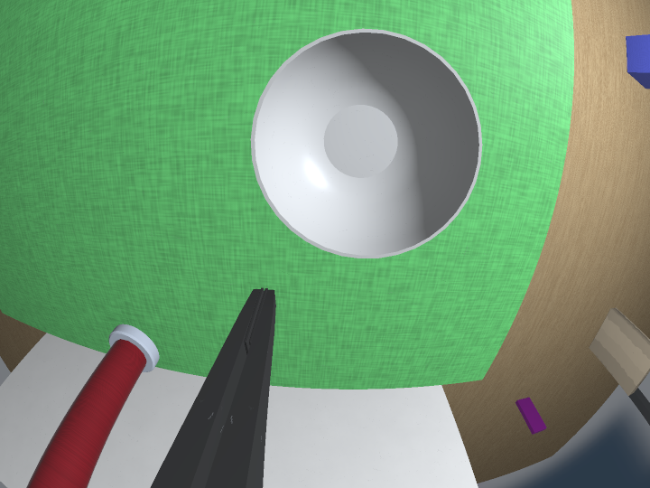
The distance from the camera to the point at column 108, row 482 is 10.8 in.
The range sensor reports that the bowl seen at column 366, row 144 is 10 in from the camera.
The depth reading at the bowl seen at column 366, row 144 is 10 in.
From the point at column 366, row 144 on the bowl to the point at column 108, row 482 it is 25.8 in.
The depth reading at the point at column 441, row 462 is 15.4 in.
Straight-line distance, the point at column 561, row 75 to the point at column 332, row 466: 26.4 in.
